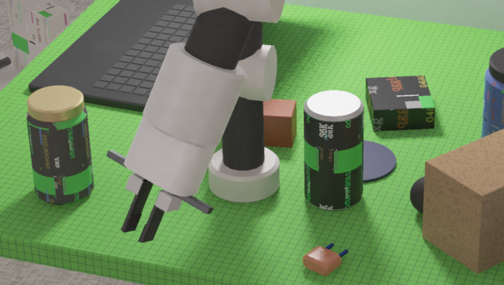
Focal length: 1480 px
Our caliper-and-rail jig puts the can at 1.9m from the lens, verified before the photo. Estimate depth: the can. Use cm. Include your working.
Distance from the camera ≈ 190.0 cm, as given
No estimate is needed, so the answer is 190.0 cm.
